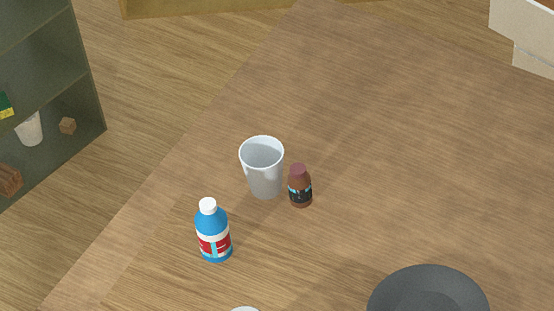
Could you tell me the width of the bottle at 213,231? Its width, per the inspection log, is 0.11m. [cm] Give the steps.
Real size ≈ 11.0 cm, as given
No estimate is needed, so the answer is 11.0 cm.
